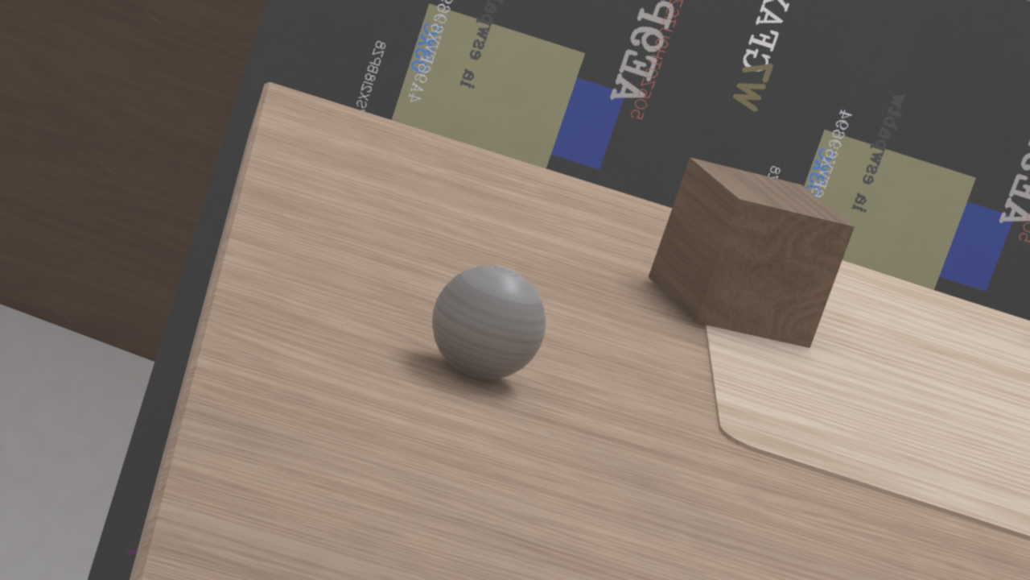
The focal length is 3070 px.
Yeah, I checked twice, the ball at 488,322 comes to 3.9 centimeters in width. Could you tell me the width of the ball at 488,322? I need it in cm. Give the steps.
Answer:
Physical size: about 3.9 cm (given)
So the width is 3.9 cm.
